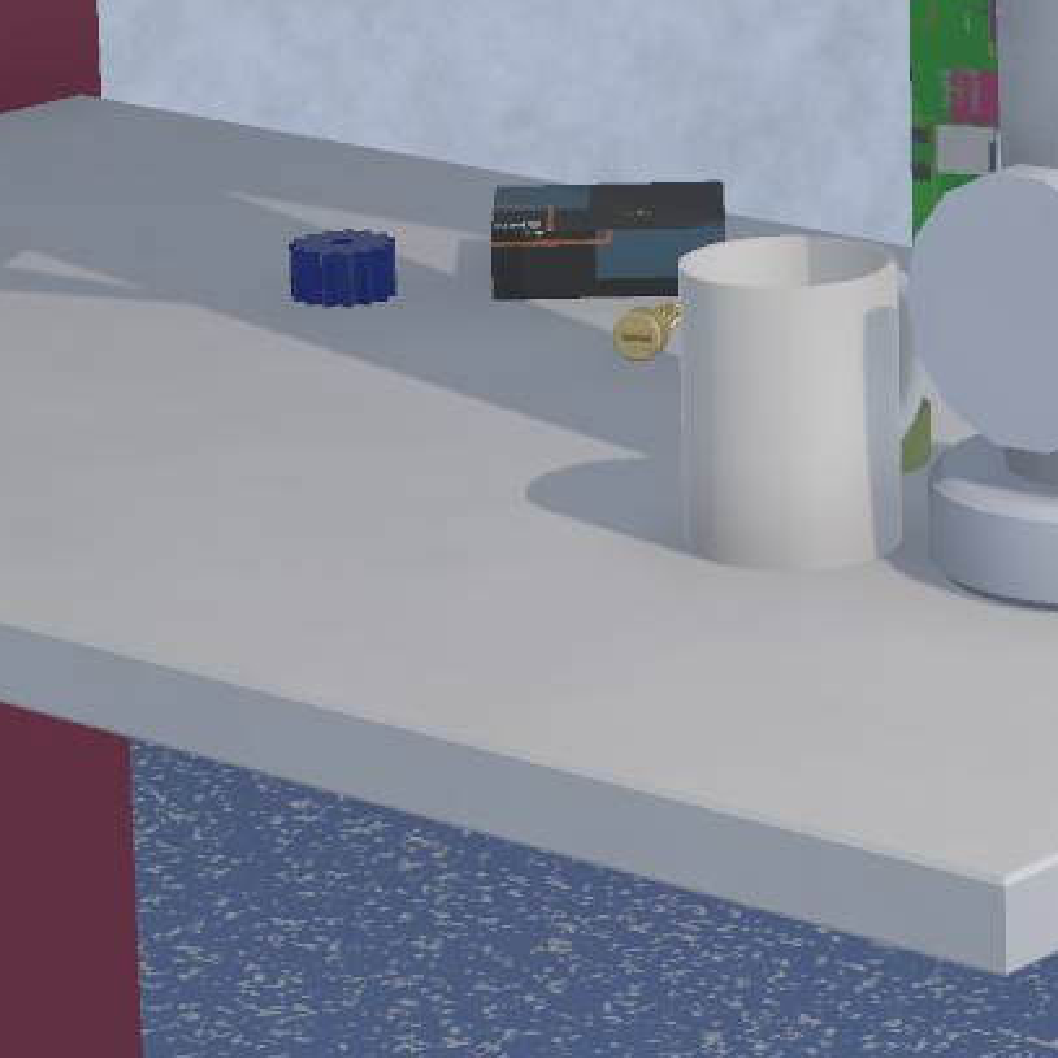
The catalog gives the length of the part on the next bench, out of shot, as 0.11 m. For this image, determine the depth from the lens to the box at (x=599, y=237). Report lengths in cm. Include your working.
Actual size ~ 9.0 cm
Edges: (491, 243), (725, 237)
Size in pixels = sqrt((725 - 491)**2 + (243 - 237)**2) = 234 px
Focal length ~ 6120 px
Depth = focal length * actual size / size in pixels = 6120 * 9.0 / 234 = 235.4 cm
